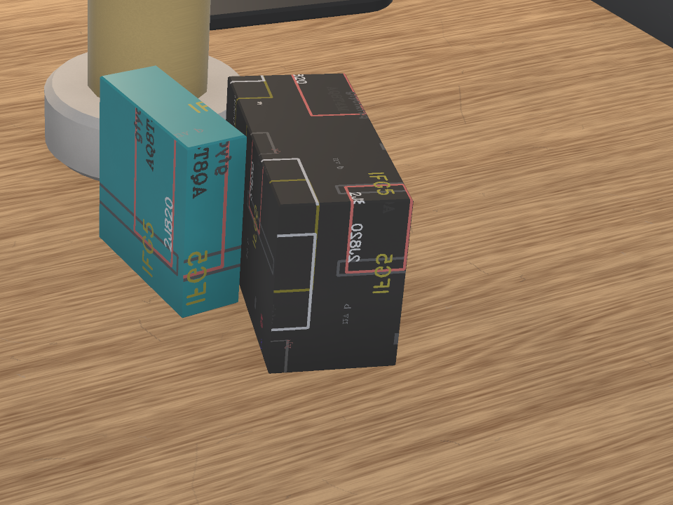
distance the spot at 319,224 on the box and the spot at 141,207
about 4.3 inches
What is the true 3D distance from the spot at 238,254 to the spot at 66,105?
about 6 inches
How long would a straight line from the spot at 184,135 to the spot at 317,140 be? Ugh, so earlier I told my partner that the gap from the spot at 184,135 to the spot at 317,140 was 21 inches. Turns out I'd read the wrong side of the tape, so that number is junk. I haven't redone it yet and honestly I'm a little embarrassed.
about 2.3 inches
